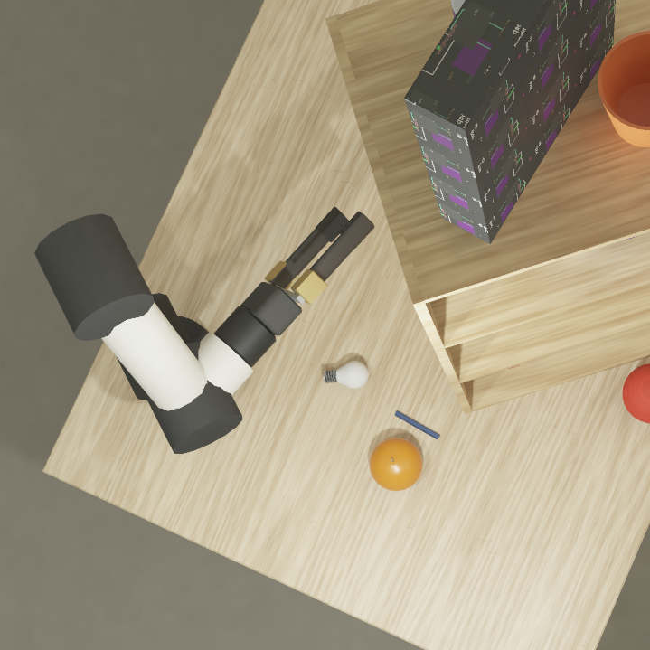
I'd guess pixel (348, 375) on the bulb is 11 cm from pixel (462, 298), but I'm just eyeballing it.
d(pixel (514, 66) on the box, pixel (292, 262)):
74.2 cm
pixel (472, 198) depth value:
115.9 cm
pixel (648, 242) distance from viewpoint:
143.9 cm
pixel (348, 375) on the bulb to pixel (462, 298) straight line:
38.8 cm
